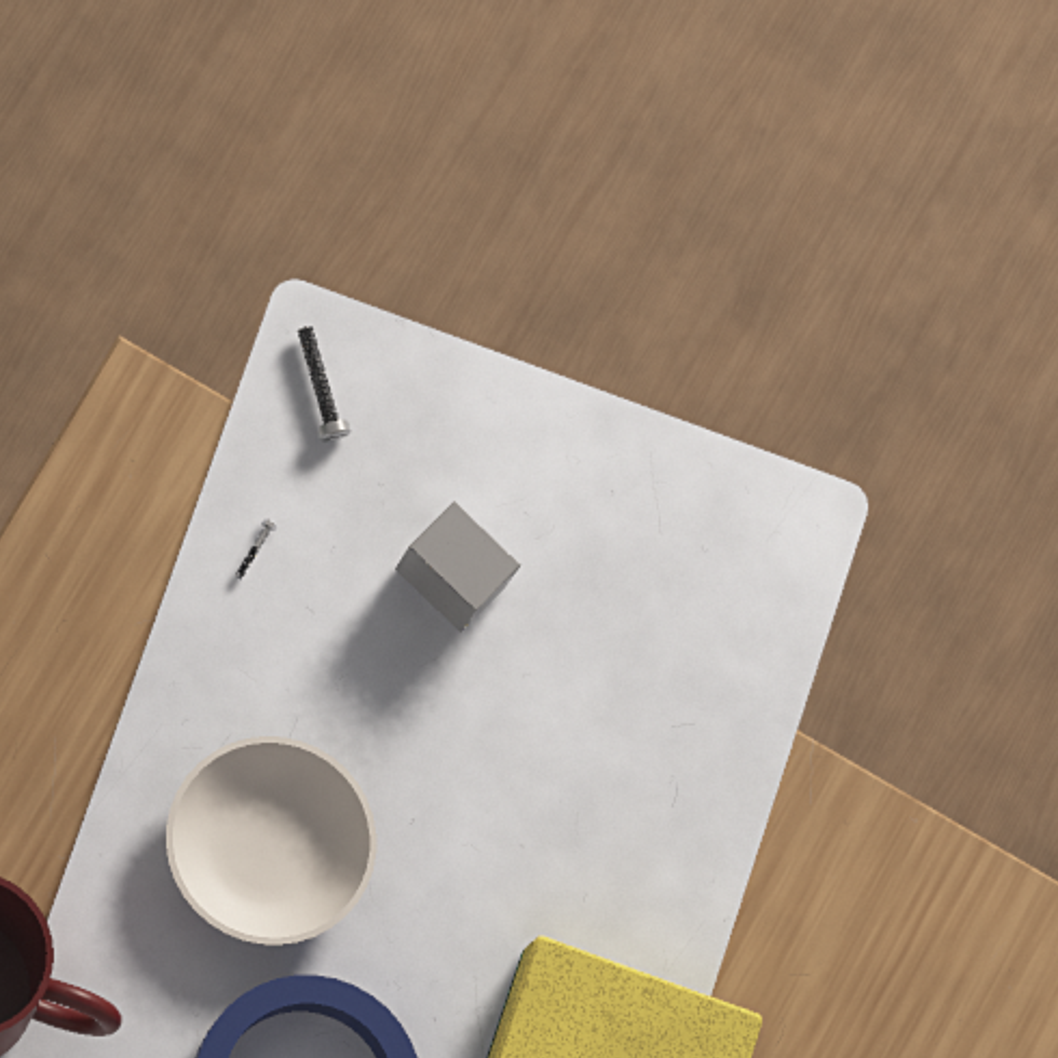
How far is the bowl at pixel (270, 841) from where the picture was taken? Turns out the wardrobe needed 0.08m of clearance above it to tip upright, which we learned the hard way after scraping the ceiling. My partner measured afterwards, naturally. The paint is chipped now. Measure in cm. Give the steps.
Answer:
Actual size: about 9.3 cm
Opposite edges: (167, 839), (374, 839)
Size in the image = 374 - 167 = 207 px
Focal length: about 4740 px
Distance from the camera = focal length * actual size / size in the image = 4740 * 9.3 / 207 = 213.0 cm
